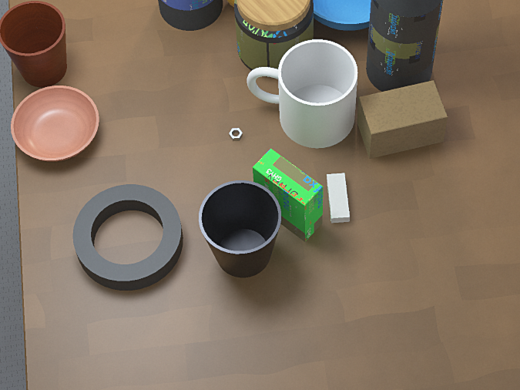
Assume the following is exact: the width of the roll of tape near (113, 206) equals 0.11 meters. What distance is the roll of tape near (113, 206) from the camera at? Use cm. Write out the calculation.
True size ≈ 11.0 cm, as given
Edges: (77, 254), (179, 220)
Apparent size = √((179 - 77)² + (254 - 220)²) = 108 px
Focal length ≈ 1270 px
Distance = focal length · true size / apparent size = 1270 · 11.0 / 108 = 129.4 cm
